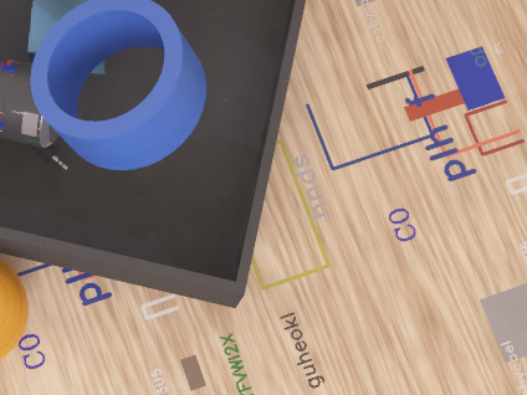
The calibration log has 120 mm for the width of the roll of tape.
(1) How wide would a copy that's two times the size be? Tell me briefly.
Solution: Going by the figure you gave, it's 240 mm.
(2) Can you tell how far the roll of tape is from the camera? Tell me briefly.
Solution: The depth is 846 mm.
